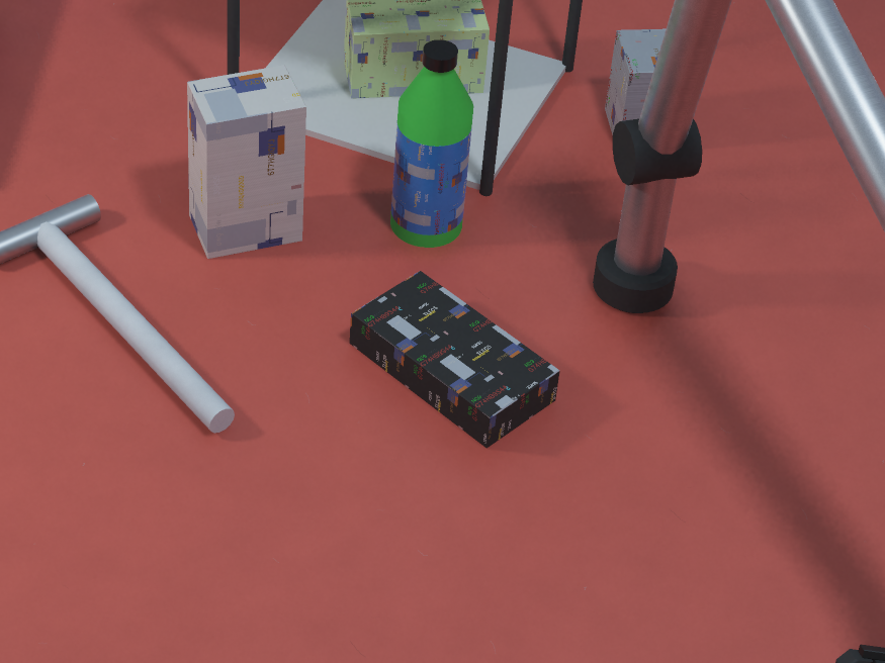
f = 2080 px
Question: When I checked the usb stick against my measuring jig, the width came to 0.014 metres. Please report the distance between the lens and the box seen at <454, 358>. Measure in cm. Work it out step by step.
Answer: Actual size ≈ 9.0 cm
Edges: (422, 398), (483, 316)
Size in pixels = √((483 - 422)² + (398 - 316)²) = 102 px
Depth = focal length · actual size / size in pixels = 2080 · 9.0 / 102 = 183.5 cm
